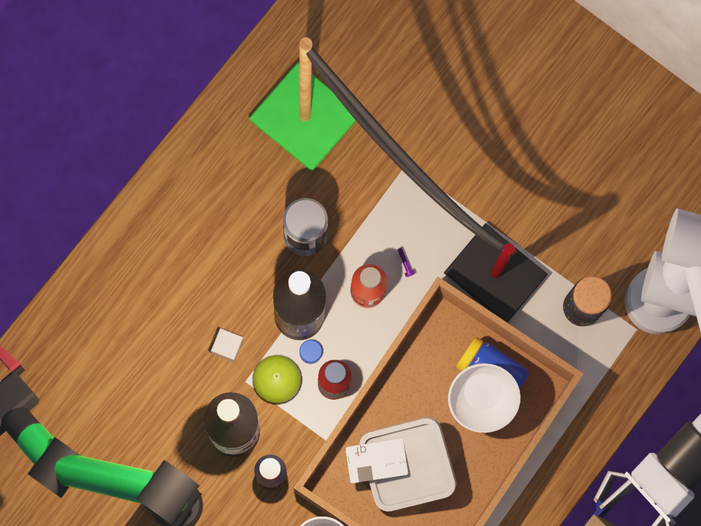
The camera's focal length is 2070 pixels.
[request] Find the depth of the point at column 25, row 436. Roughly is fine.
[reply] About 2.9 meters
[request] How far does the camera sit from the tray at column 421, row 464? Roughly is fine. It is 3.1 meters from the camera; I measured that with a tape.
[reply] 3.1 meters
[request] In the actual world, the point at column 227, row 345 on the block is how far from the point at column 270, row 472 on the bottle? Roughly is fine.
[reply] About 0.2 meters
